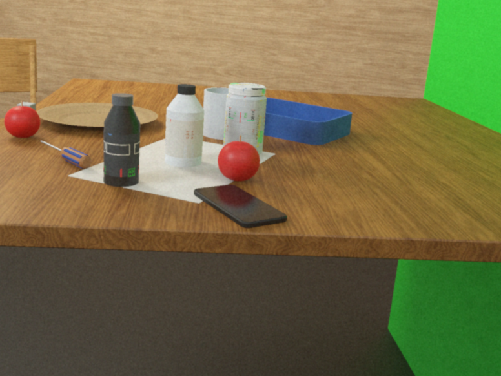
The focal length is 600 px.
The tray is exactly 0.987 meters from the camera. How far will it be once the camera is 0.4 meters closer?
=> 0.587 meters
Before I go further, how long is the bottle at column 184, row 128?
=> Around 0.111 meters
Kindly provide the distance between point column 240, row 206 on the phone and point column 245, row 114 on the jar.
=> Around 0.233 meters
